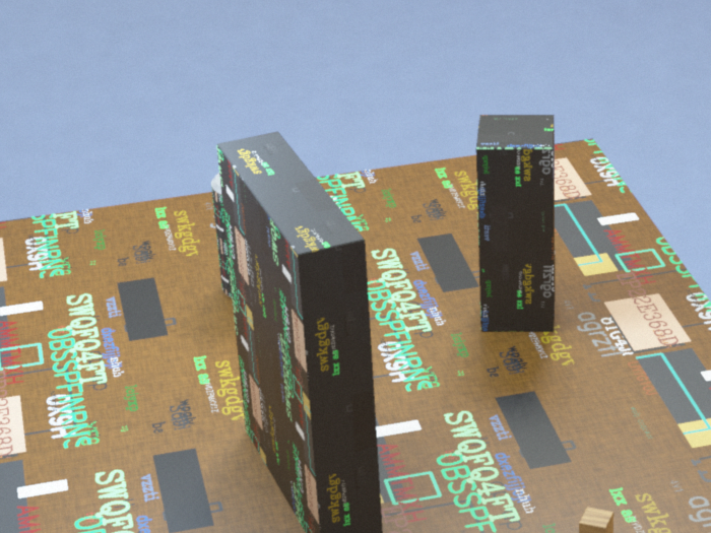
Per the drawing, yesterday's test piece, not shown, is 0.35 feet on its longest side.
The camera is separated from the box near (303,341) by 4.8 feet.
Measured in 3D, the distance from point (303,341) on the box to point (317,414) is 0.2 feet.
